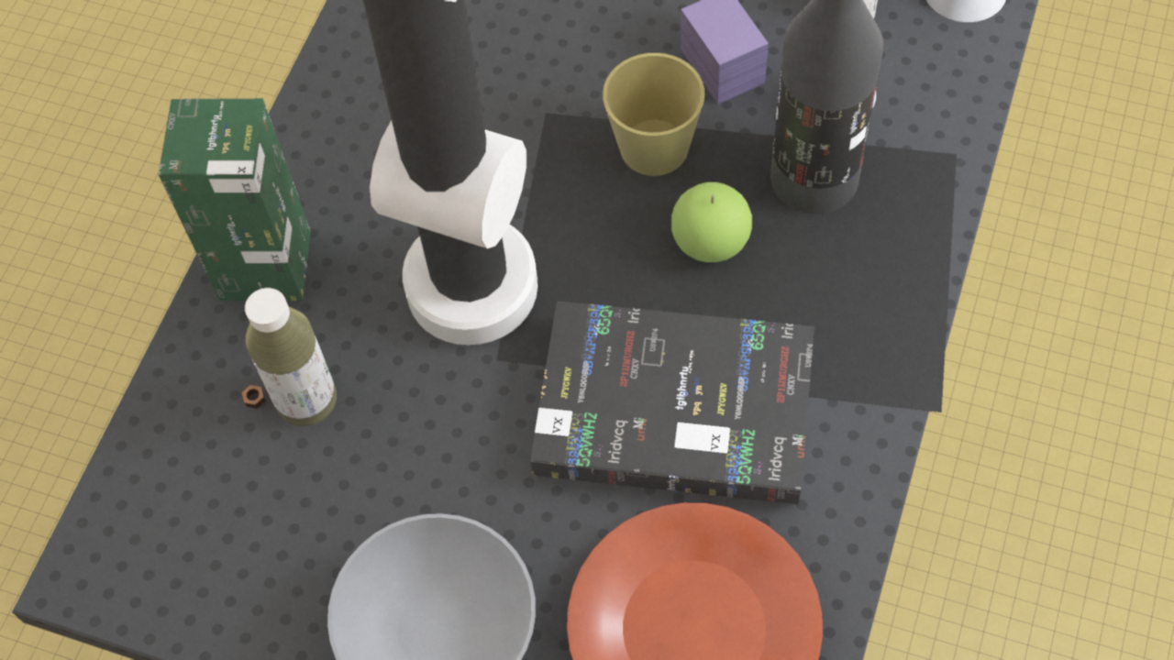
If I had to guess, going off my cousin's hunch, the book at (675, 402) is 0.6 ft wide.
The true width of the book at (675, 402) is 0.5 ft.
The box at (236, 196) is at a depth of 4.1 ft.
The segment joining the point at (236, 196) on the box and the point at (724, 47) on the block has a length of 1.5 ft.
